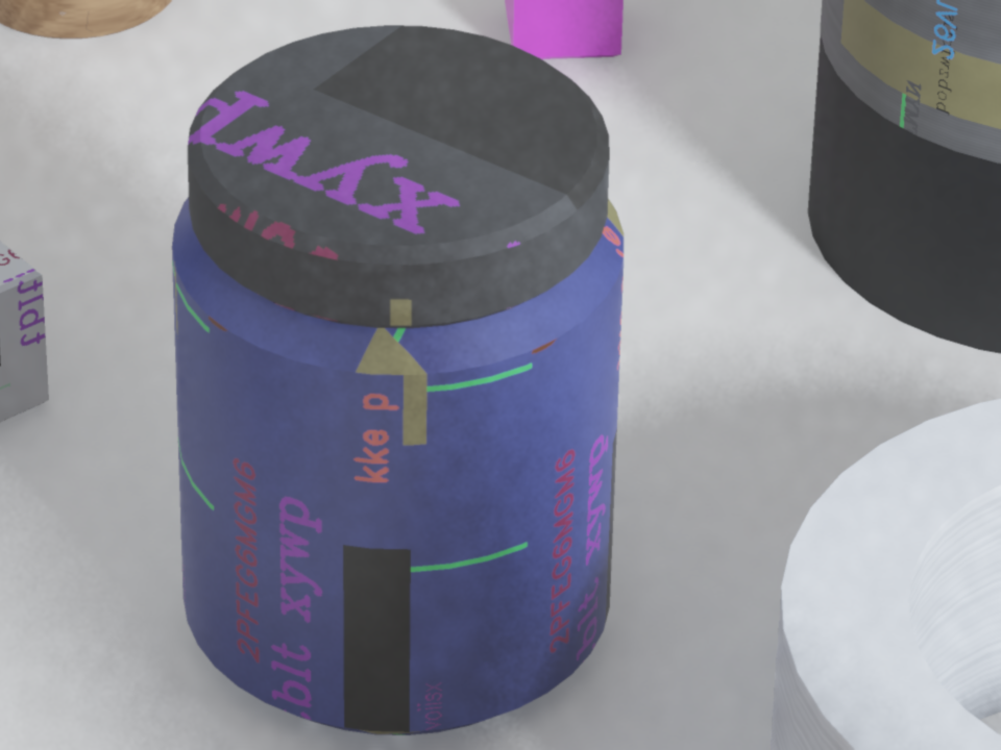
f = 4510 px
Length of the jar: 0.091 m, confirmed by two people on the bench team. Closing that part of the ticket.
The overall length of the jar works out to 0.091 m.
